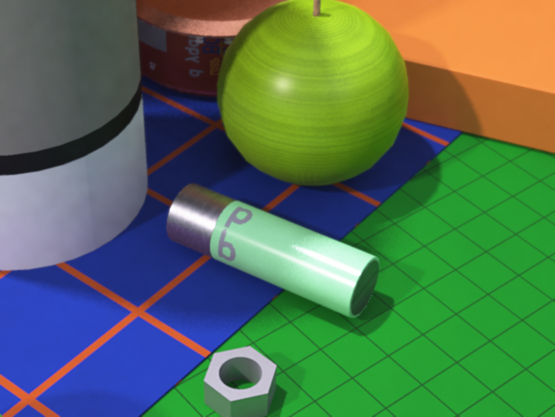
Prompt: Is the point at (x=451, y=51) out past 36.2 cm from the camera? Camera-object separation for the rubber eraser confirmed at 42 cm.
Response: Yes

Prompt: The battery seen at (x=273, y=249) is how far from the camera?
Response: 36.5 cm

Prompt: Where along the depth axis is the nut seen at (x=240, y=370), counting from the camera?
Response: 34.5 cm

